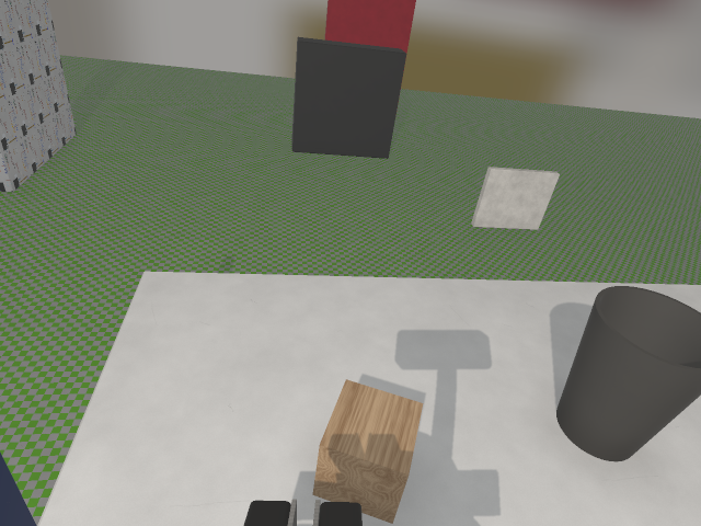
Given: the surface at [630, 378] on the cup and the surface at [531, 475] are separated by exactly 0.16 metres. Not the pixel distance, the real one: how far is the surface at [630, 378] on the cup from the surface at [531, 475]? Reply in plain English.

0.16 metres

